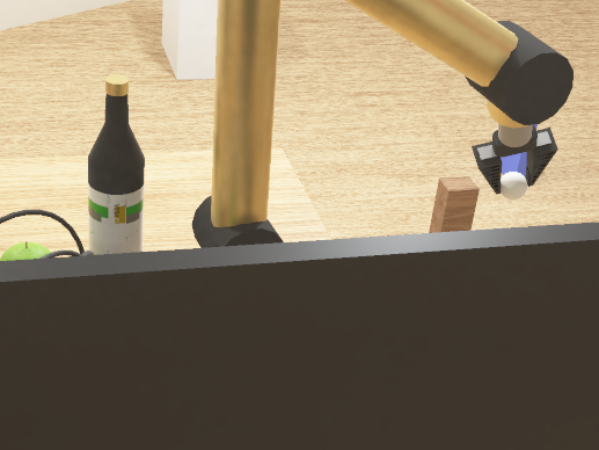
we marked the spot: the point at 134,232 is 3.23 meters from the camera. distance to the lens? Depth: 3.23 meters.
